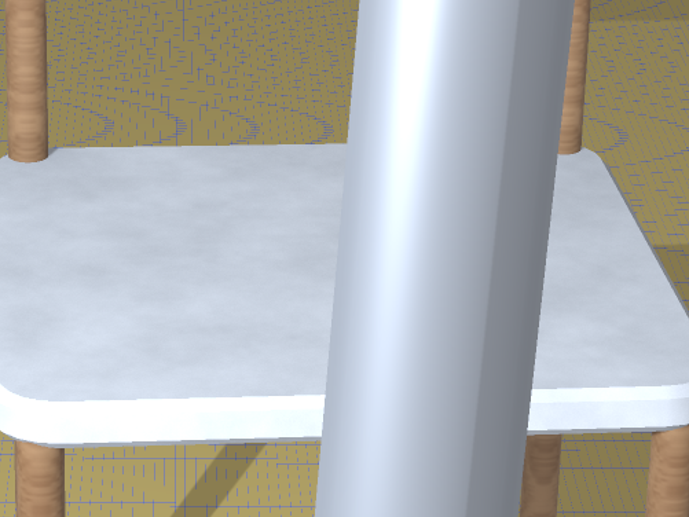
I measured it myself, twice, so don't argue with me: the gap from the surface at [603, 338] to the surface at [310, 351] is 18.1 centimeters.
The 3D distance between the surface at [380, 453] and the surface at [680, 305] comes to 122.7 centimeters.
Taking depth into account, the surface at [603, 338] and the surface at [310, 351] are 18.1 centimeters apart.
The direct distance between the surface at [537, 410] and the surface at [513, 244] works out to 110.8 centimeters.
